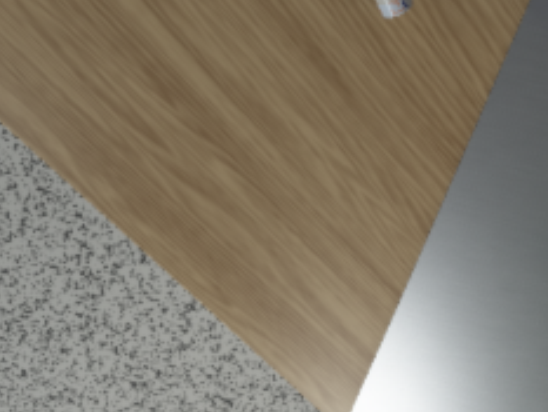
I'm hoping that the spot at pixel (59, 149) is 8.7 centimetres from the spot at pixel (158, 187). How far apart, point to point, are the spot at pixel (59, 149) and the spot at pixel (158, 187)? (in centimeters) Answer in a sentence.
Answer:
It's about 5 centimetres.
